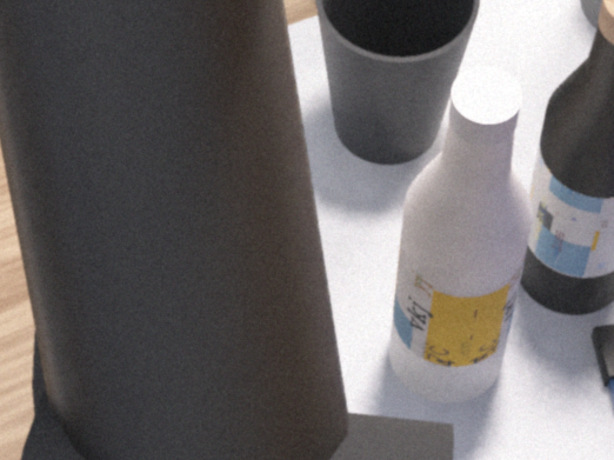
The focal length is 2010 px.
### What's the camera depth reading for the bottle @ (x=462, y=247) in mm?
approx. 912 millimetres

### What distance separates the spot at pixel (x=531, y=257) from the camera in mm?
approx. 1043 millimetres

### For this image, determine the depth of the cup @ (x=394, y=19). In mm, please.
approx. 1101 millimetres

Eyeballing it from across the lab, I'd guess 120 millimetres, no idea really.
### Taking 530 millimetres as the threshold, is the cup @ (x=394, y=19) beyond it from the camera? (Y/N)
Y

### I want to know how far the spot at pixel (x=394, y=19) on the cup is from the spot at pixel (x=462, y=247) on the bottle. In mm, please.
approx. 227 millimetres

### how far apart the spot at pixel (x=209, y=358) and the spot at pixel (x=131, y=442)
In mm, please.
approx. 29 millimetres

